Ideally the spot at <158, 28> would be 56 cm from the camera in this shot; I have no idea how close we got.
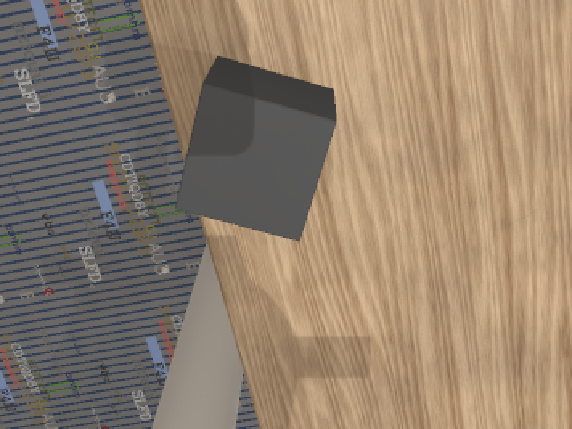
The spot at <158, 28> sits 42.4 cm from the camera.
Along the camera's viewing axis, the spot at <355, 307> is 48.2 cm out.
